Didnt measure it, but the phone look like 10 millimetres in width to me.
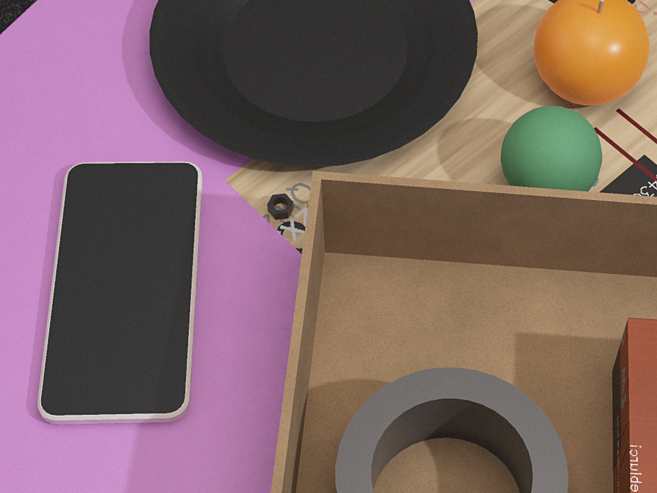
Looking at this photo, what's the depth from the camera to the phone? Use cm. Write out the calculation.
True size ≈ 7.7 cm
Edge pixels: (51, 289), (195, 297)
Size in the image = √((195 - 51)² + (297 - 289)²) = 144 px
Focal length ≈ 1350 px
Depth = focal length · true size / size in the image = 1350 · 7.7 / 144 = 72.2 cm
